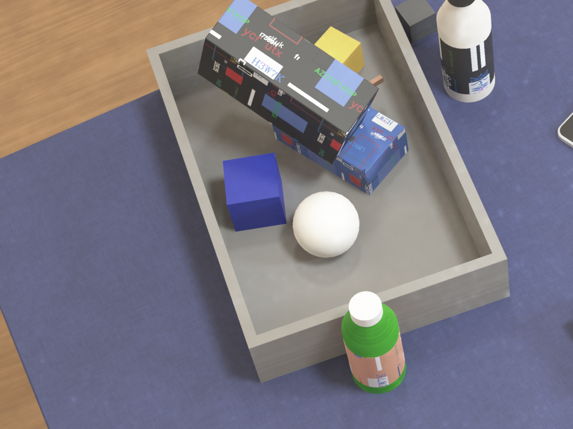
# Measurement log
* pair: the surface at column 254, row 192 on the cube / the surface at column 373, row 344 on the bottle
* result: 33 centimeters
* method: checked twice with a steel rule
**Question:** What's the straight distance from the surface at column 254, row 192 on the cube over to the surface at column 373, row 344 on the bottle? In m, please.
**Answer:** 0.33 m.

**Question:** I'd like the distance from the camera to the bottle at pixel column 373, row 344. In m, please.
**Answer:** Roughly 2.26 m.

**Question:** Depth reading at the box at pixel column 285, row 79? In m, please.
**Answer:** Roughly 2.38 m.

